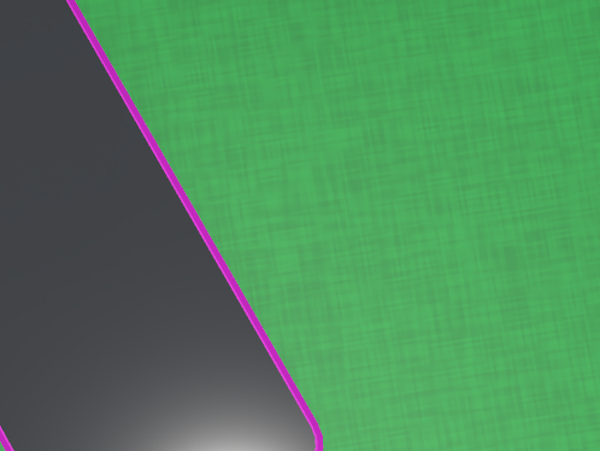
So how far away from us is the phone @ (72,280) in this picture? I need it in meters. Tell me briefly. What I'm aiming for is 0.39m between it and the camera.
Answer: Looks like 0.374m.
